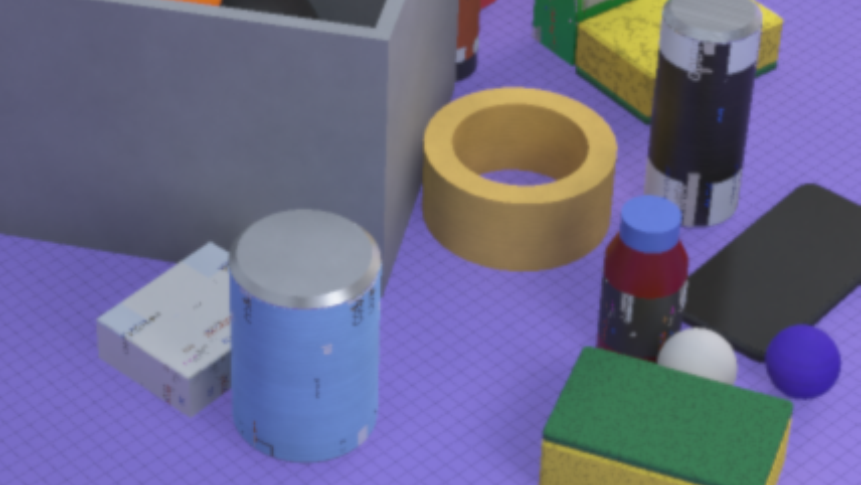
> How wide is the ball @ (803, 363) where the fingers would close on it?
0.036 metres
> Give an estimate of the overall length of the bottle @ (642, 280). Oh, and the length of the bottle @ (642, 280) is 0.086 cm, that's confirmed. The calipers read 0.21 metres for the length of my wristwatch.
It looks closer to 0.086 metres, so I'd double-check that 0.086 cm.
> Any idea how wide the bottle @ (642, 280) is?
0.041 metres
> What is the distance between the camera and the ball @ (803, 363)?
1.194 metres
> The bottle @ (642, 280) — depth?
1.196 metres
